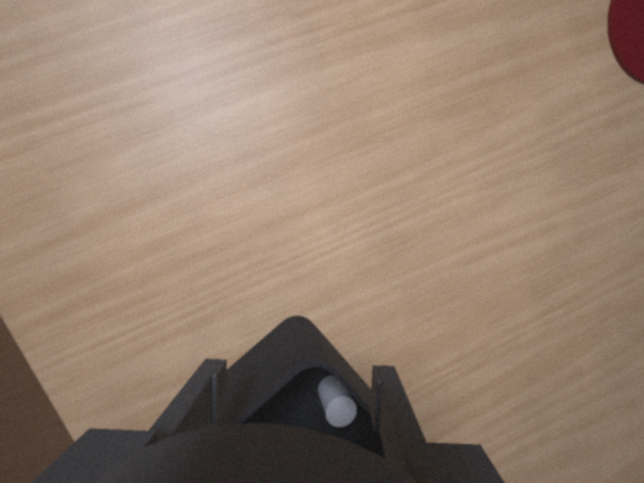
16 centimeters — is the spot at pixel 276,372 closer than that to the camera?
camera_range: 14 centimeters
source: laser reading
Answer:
Yep.
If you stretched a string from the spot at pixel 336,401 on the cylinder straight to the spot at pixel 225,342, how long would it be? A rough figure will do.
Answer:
7 centimeters.
